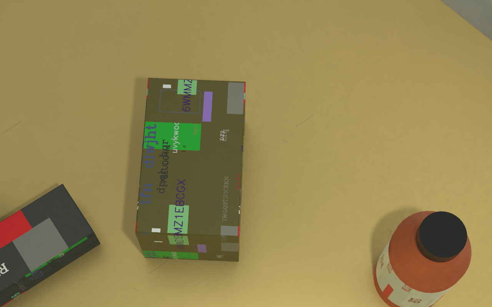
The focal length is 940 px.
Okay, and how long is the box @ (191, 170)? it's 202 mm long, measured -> 202 mm
